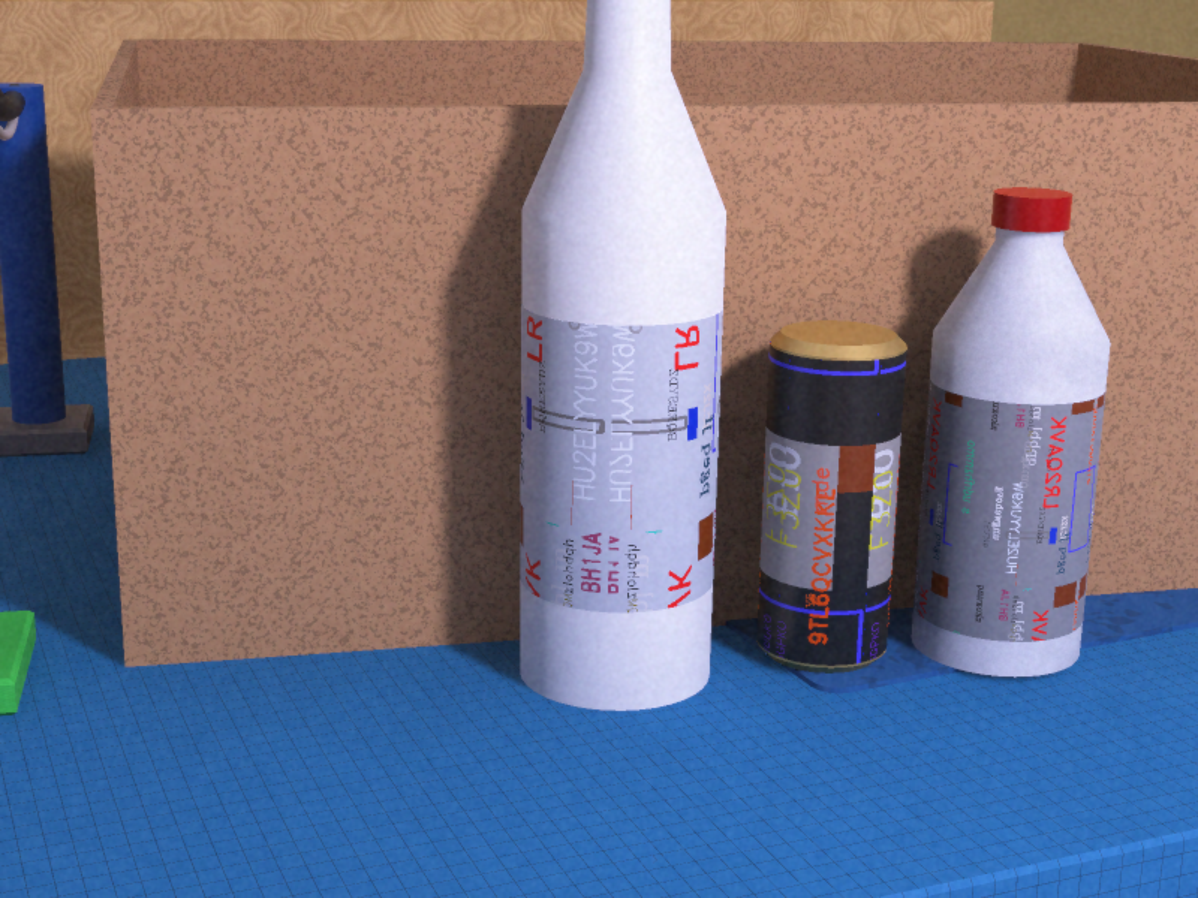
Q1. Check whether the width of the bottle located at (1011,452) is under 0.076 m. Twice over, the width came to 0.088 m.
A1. No

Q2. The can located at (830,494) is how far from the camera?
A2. 0.911 m

